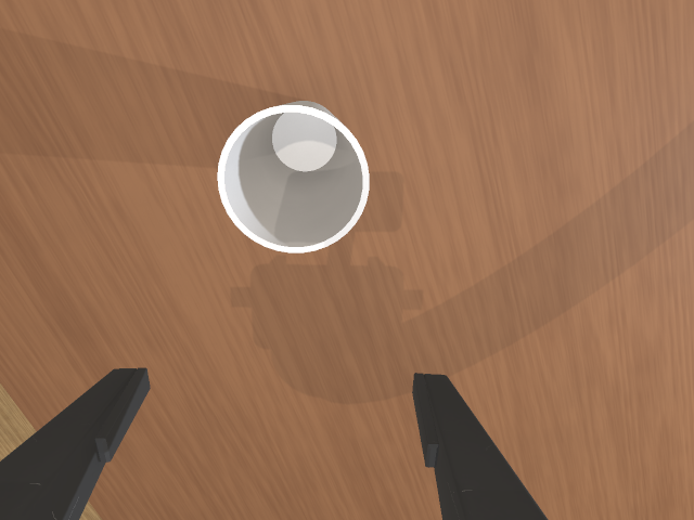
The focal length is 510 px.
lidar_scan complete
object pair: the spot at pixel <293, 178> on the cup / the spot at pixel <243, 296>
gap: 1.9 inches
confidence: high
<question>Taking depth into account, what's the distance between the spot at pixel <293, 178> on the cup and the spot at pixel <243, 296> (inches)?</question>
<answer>1.9 inches</answer>
